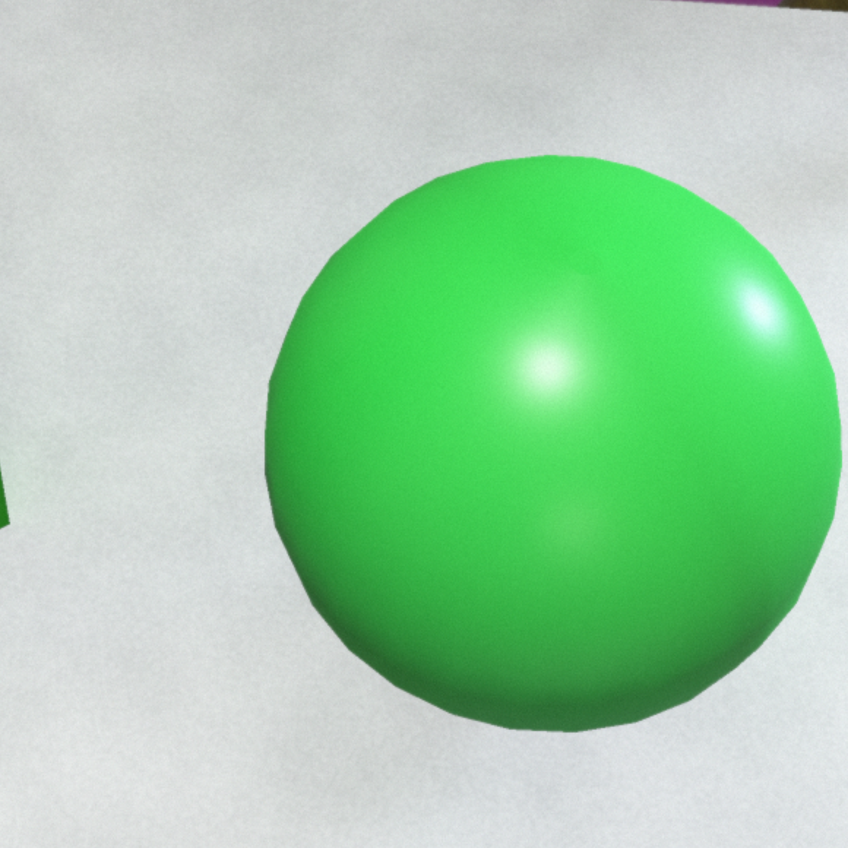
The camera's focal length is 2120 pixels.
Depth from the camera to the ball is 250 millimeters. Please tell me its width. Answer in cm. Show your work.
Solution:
Distance from the camera = 25.0 cm (from the question)
Edge pixels: (265, 443), (841, 443)
Size in pixels = 841 - 265 = 576 px
True size = distance from the camera * size in pixels / focal length = 25.0 * 576 / 2120 = 6.8 cm
